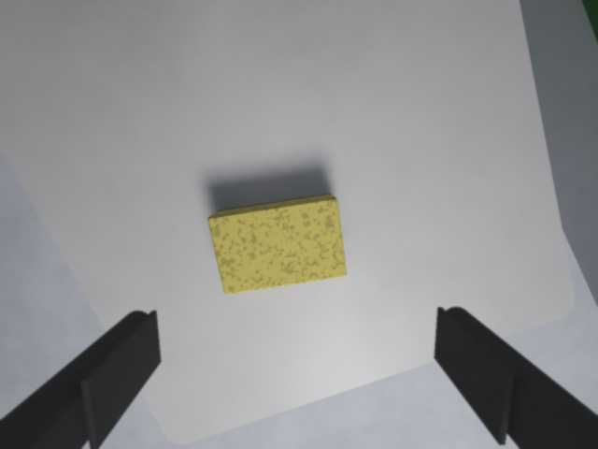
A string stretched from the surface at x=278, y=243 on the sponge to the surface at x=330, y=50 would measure 16.4 cm.
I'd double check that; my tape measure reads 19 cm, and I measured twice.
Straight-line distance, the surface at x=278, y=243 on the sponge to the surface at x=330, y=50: 19 cm.
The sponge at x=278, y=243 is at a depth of 28.8 cm.
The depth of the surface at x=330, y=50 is 28.5 cm.
